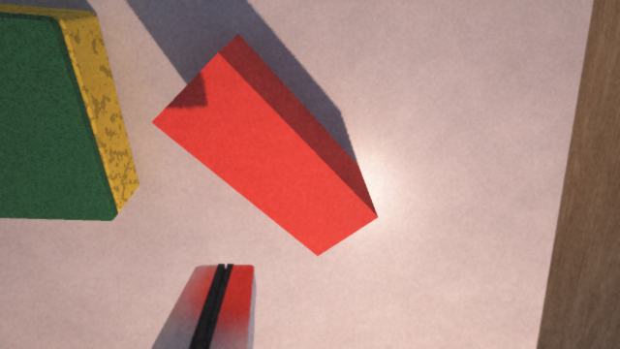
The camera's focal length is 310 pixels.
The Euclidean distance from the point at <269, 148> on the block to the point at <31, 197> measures 12.2 centimeters.
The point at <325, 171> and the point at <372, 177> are 7 centimeters apart.
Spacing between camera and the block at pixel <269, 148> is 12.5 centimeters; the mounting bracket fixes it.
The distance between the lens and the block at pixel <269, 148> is 12.5 centimeters.
